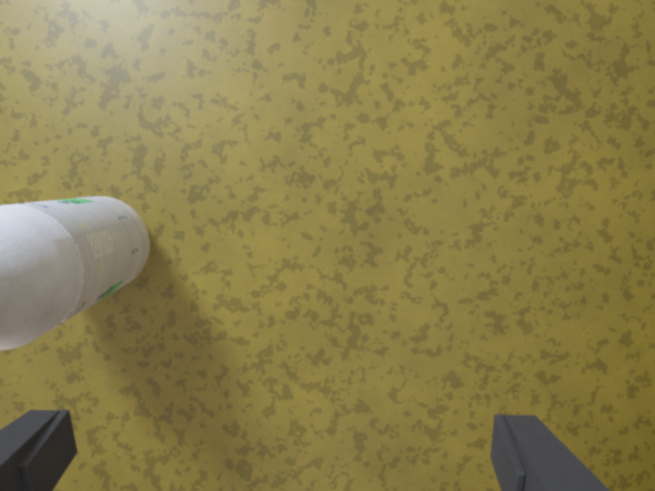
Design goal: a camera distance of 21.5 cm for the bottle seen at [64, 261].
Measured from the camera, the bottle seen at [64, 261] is 24.1 cm away.
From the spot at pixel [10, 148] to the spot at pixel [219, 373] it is 19.3 cm.
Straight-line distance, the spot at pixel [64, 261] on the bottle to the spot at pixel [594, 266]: 32.1 cm.
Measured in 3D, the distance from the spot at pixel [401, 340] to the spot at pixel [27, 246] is 23.8 cm.
